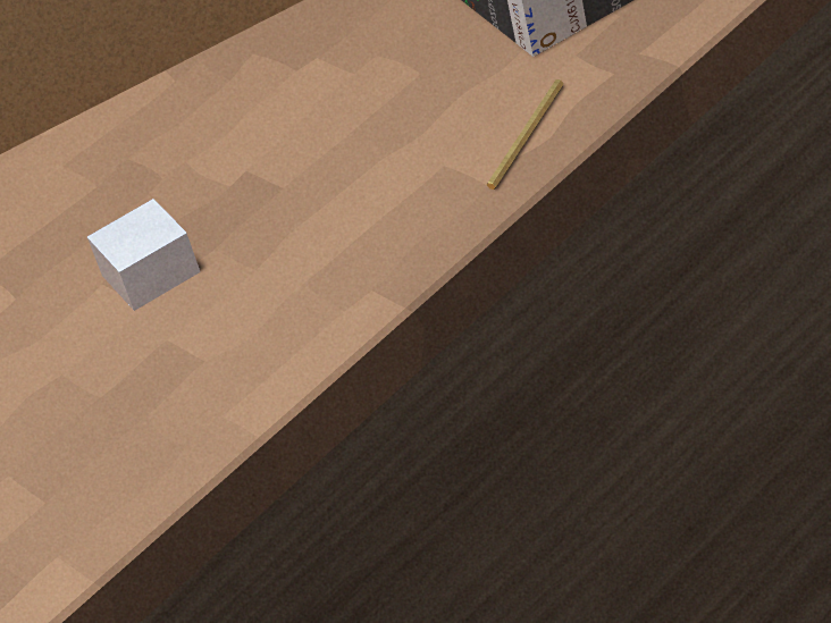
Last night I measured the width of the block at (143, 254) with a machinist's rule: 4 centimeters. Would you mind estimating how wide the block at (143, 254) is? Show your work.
Real size ≈ 4.0 cm (your figure)
So the width is 4.0 cm.
